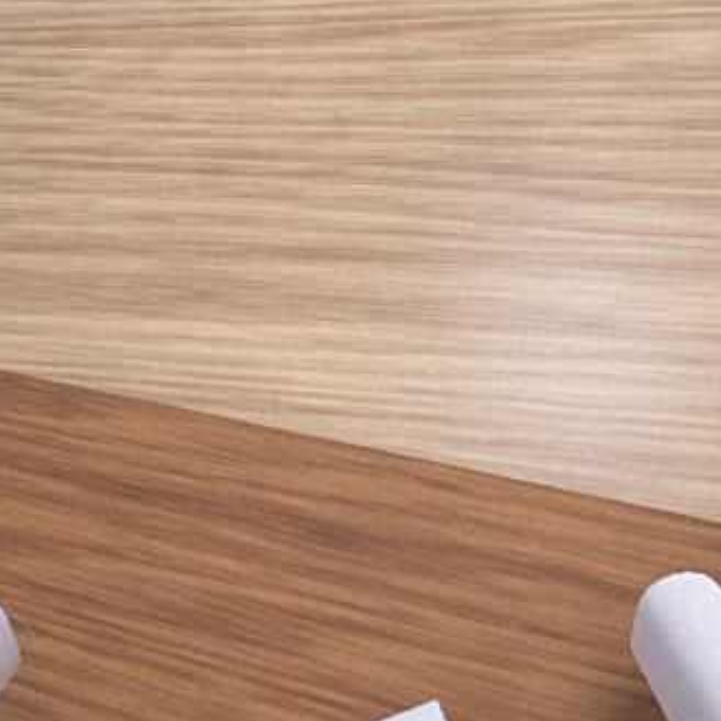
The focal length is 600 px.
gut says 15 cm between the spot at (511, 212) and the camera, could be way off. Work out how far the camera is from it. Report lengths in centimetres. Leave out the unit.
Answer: 17
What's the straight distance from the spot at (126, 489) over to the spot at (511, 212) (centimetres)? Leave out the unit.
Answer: 12
